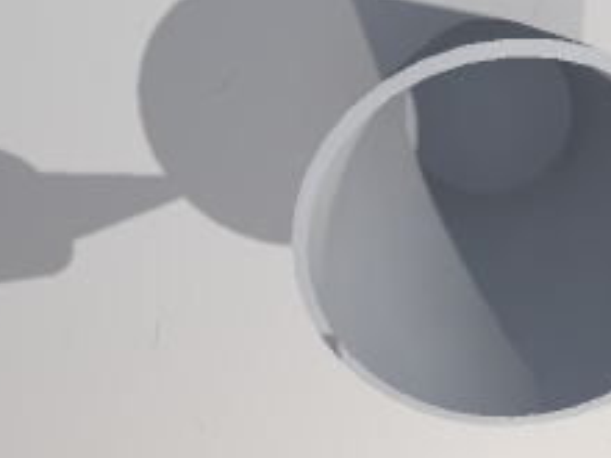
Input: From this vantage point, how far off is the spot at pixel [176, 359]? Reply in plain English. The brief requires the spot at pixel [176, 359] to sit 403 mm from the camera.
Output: Approximately 290 mm.
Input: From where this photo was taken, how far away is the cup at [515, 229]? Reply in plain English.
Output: Roughly 196 mm from the viewpoint.
